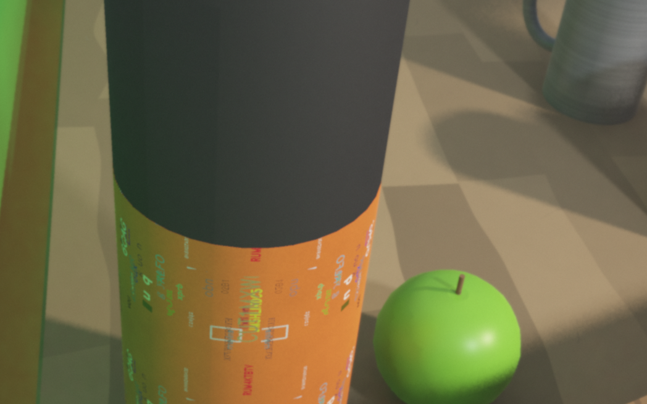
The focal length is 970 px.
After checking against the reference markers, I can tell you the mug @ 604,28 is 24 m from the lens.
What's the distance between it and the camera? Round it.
About 24 inches, going by the photo. Is 24 m a typo?
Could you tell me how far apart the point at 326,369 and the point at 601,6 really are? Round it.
It's about 14 inches.
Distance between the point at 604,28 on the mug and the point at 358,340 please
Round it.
~11 inches
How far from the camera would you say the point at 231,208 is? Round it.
I'd estimate 11 inches.
